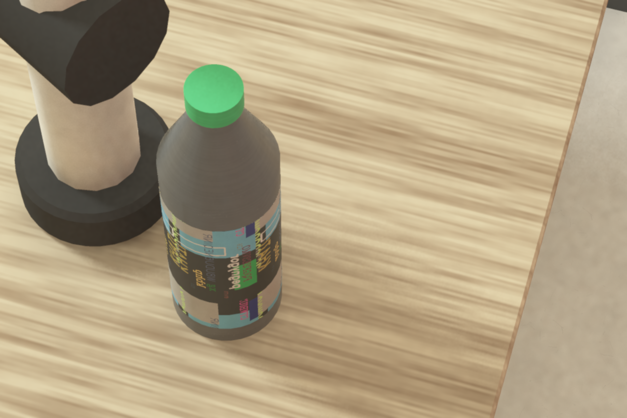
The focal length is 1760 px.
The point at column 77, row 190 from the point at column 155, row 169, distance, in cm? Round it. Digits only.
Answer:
5
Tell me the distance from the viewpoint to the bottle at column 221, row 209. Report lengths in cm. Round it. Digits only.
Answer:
91
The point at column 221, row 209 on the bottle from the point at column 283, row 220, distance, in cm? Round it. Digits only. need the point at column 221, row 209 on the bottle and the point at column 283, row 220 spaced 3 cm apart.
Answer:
17
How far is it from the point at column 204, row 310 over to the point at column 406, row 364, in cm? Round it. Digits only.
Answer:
12
